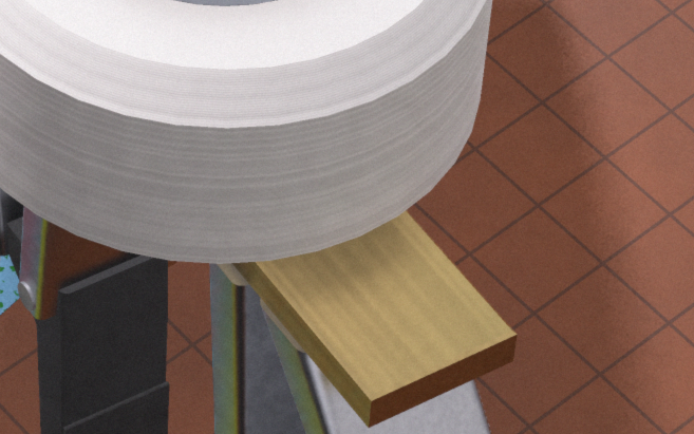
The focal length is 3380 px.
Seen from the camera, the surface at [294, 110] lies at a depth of 0.396 metres.
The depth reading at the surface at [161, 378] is 0.515 metres.
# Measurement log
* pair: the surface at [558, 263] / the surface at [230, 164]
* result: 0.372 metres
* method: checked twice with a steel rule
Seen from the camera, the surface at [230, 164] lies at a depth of 0.399 metres.
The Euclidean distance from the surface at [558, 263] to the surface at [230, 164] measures 0.372 metres.
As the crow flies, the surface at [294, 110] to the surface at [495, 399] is 0.354 metres.
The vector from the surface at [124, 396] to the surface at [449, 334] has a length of 0.111 metres.
